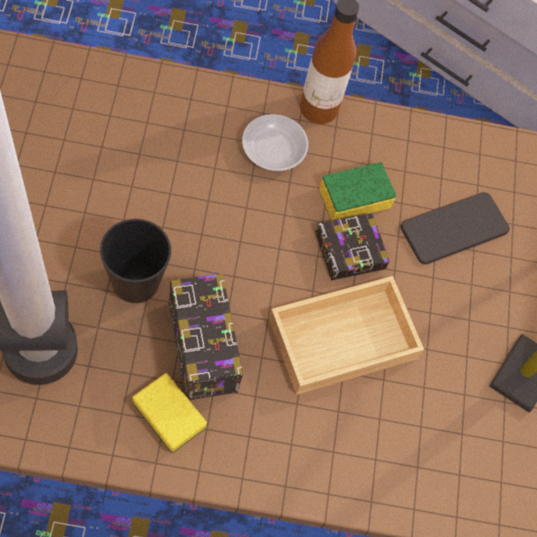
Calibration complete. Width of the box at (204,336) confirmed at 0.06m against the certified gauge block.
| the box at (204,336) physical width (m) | 0.06 |
